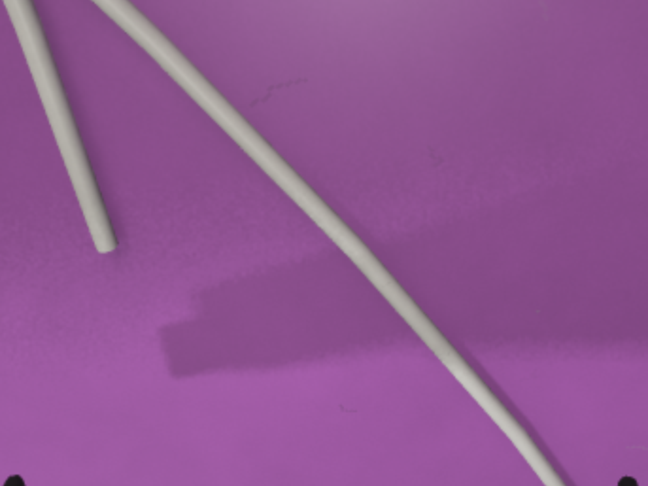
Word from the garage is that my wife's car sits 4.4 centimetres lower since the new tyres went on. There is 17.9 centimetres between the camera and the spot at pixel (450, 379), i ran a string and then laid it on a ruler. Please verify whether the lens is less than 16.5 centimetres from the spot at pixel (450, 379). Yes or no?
No
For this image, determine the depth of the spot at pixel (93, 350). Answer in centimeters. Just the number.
17.8
